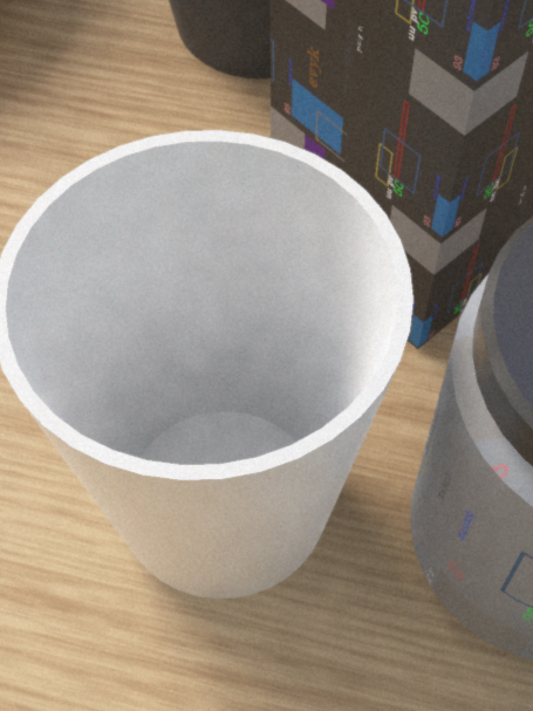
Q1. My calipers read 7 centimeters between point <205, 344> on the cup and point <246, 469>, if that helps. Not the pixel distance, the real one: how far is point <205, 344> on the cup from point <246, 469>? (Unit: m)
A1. 0.07 m

